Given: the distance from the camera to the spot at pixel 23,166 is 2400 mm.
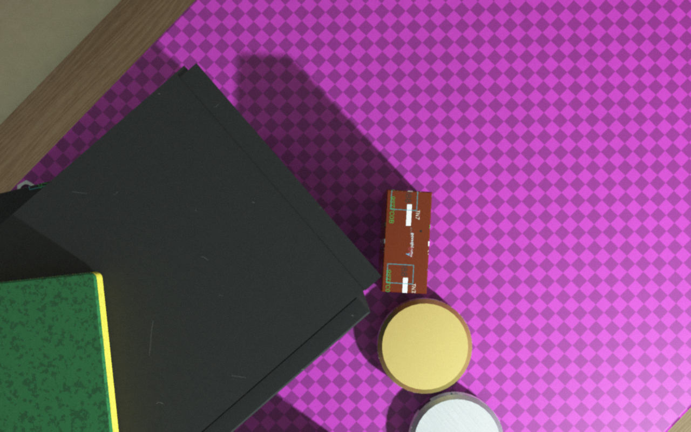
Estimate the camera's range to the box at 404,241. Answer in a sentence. That's 1316 mm.
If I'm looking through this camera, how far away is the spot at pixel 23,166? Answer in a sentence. It's 2400 mm, as stated.
